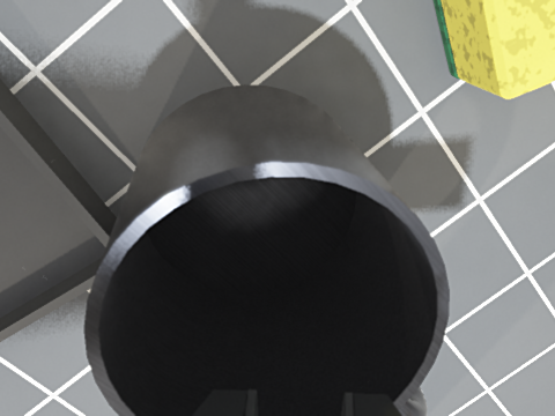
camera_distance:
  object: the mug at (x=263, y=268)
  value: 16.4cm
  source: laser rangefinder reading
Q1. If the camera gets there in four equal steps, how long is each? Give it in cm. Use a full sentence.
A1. It works out to 4.1 centimetres.

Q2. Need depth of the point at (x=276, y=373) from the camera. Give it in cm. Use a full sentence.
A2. The range from the camera to the point at (x=276, y=373) is 13.4 centimetres.

